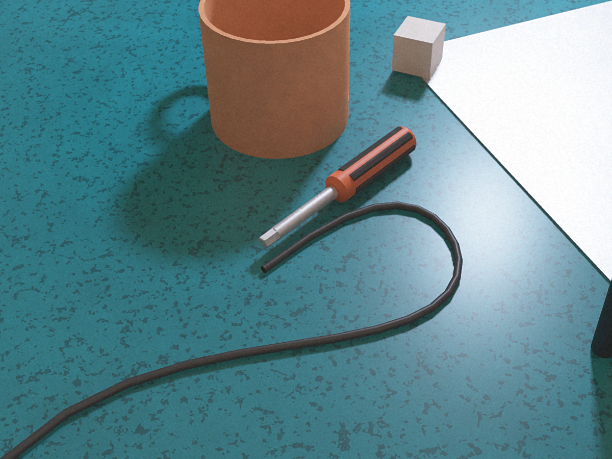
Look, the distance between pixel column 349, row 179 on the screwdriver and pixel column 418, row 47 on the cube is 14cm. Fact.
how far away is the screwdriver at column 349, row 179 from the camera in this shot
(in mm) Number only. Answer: 508
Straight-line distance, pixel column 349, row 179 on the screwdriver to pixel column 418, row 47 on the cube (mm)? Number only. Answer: 140
